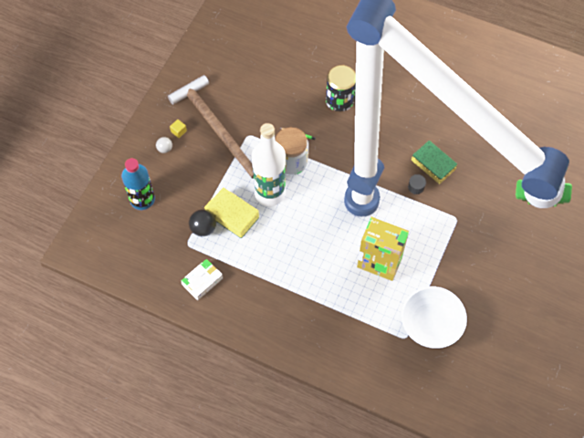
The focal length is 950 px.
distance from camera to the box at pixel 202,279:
2.22 m
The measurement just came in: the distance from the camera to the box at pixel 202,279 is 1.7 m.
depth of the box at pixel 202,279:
1.7 m
